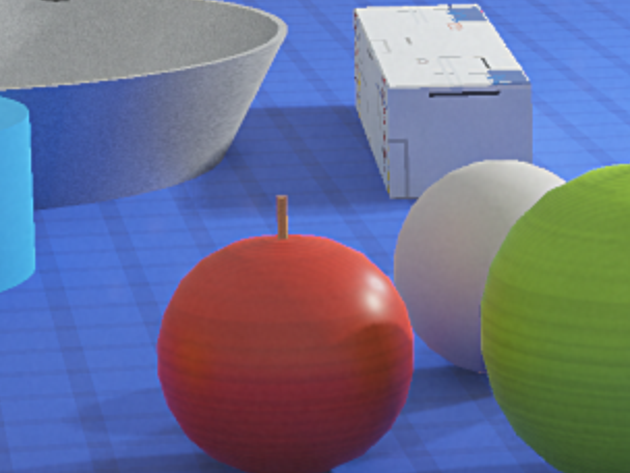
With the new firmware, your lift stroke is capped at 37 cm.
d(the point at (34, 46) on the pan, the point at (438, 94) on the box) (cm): 23.9
